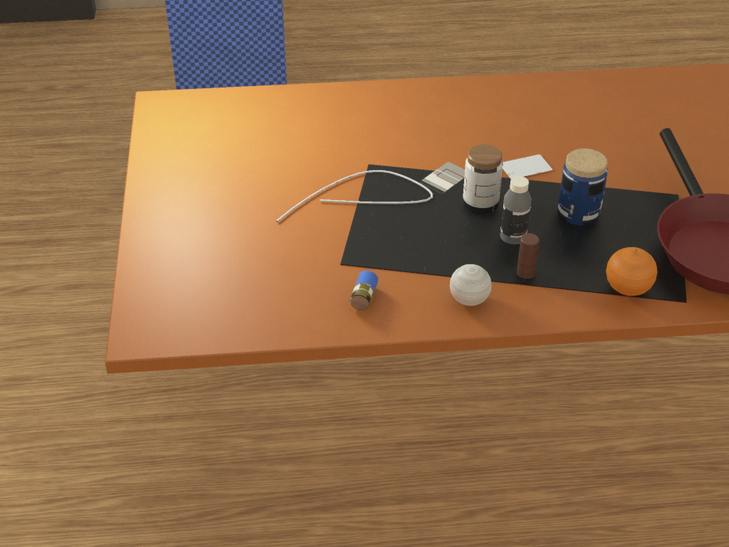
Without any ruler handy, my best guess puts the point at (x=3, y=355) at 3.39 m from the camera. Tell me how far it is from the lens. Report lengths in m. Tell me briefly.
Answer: About 2.93 m from the camera.
